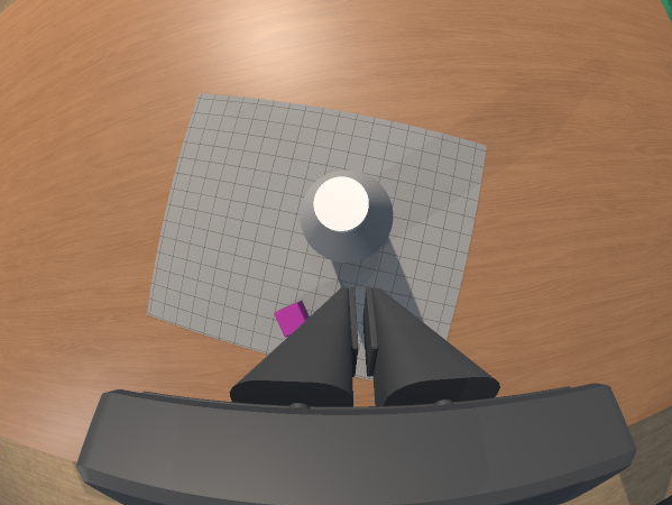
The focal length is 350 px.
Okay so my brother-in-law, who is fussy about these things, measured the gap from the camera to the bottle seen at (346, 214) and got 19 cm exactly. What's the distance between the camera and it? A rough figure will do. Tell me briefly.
The stated value is 19 cm.
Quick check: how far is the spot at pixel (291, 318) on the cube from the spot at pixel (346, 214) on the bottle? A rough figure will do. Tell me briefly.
Straight line: 19 cm.
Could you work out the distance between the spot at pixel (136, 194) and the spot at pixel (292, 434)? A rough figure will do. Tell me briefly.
It comes to 43 cm.
